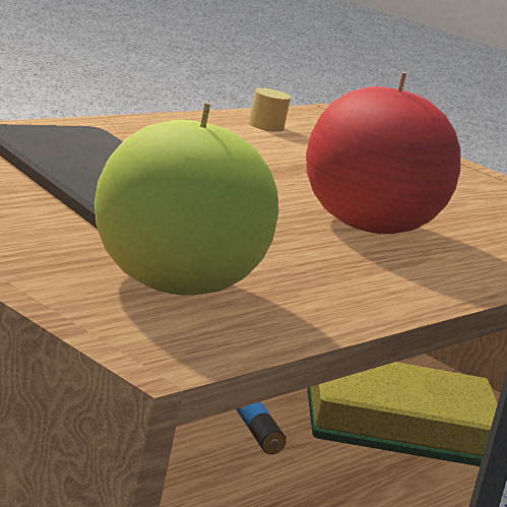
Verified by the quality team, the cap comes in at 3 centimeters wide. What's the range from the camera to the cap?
Seen from the camera, the cap lies at a depth of 119 centimeters.
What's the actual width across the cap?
The cap measures 3 centimeters across.
